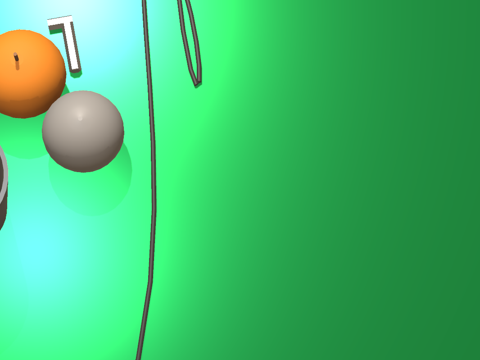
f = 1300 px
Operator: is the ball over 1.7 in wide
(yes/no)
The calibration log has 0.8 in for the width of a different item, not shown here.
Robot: Yes.
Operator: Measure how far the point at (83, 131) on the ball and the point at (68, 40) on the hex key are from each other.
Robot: 3.9 in.
